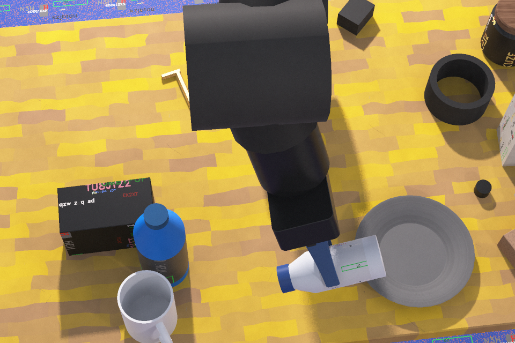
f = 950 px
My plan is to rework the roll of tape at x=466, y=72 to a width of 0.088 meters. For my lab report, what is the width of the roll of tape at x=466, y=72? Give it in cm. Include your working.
Depth ≈ 139.0 cm
Opposite edges: (428, 79), (490, 99)
Span in the image = √((490 − 428)² + (99 − 79)²) = 65 px
Real span = depth × span in the image ÷ focal length = 139.0 × 65 ÷ 950 = 9.5 cm
